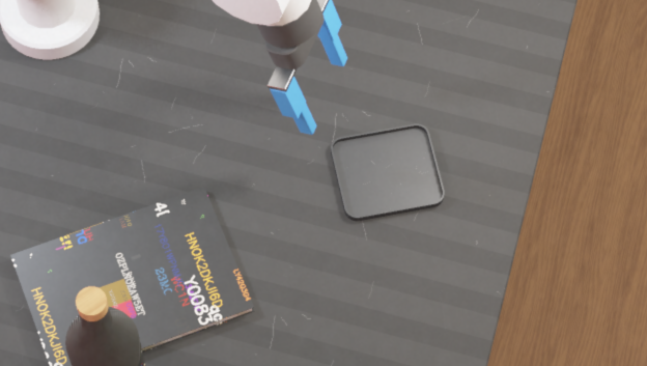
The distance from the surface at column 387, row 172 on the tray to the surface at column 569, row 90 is 0.94 m.
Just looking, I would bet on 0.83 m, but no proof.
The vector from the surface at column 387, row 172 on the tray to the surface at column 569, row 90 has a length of 0.94 m.
